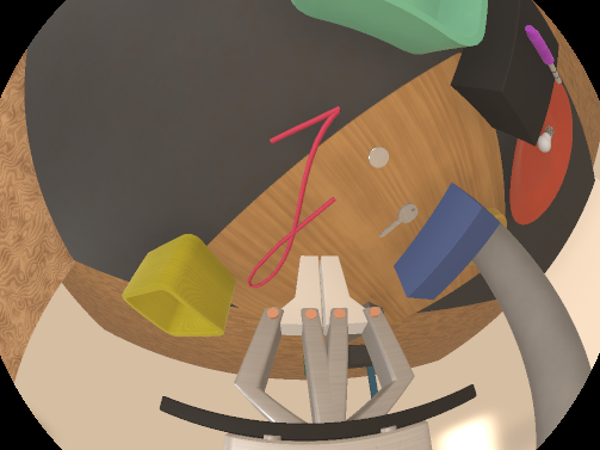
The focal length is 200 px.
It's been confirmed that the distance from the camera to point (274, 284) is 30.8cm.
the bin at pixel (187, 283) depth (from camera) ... 20.4cm
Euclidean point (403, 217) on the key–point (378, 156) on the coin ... 8.9cm
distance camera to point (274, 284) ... 30.8cm
